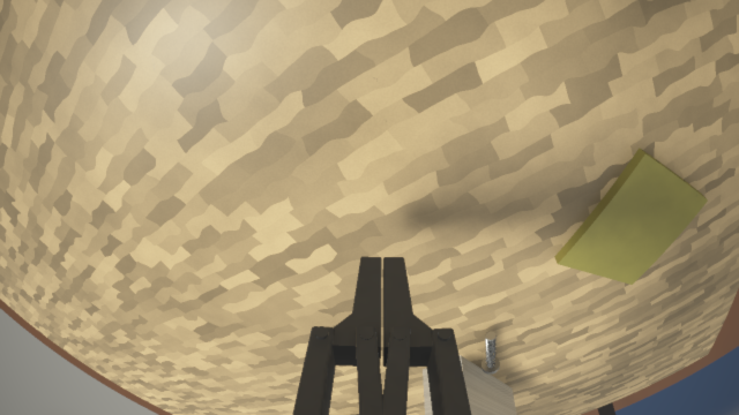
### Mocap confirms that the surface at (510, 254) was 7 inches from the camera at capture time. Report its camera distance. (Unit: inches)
7 inches

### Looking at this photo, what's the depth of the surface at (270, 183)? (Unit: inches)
6 inches

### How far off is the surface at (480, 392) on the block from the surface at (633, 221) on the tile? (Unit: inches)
7 inches

